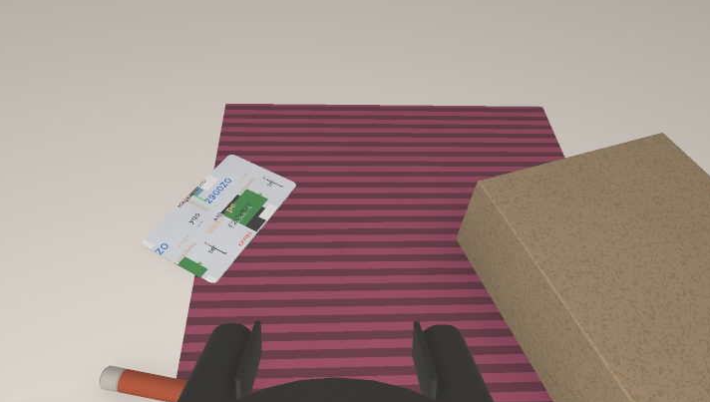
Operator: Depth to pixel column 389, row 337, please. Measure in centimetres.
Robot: 25.9cm.
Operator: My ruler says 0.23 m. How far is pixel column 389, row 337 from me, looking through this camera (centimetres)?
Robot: 23cm.
